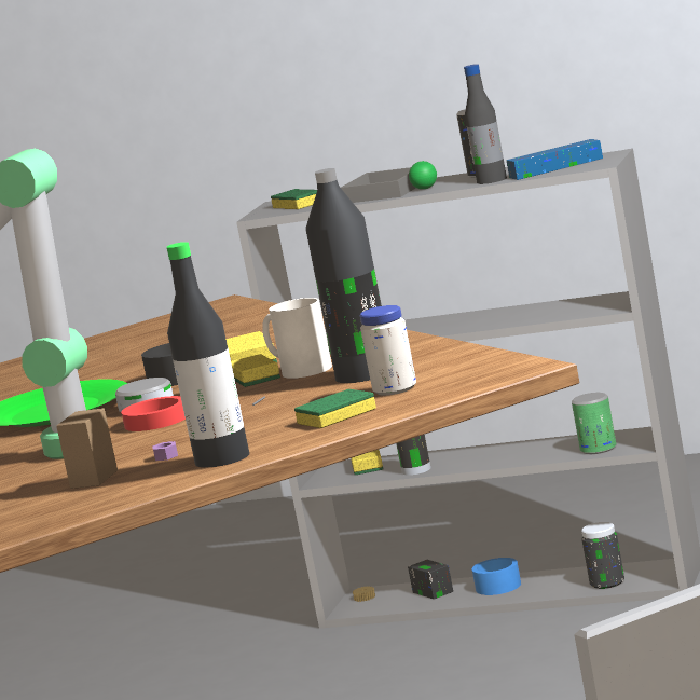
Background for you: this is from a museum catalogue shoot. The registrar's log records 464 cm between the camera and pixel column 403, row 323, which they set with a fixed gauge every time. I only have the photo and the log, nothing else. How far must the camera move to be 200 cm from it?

264 cm

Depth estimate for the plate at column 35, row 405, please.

511 cm

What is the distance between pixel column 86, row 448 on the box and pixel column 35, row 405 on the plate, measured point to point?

73 cm

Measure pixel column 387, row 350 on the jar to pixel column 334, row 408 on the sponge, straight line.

18 cm

